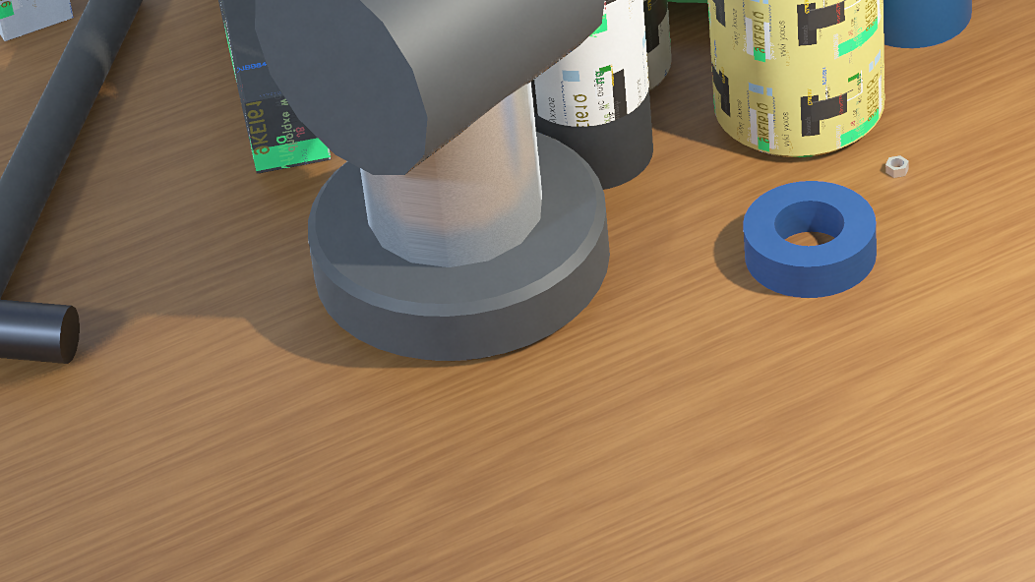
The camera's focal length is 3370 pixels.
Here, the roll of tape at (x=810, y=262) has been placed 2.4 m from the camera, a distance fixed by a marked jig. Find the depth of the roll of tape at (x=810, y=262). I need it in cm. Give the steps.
Distance = 240.0 cm (from the question)
So the depth is 240.0 cm.
